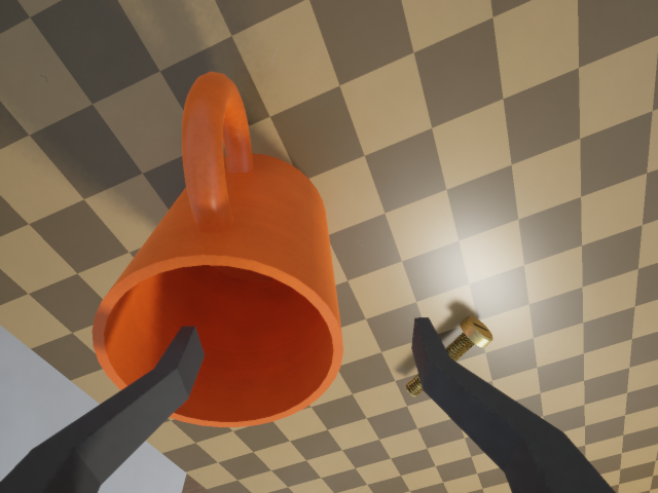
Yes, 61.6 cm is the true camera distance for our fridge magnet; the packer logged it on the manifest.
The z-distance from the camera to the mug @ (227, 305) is 16.9 cm.
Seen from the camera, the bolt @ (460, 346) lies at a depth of 21.4 cm.
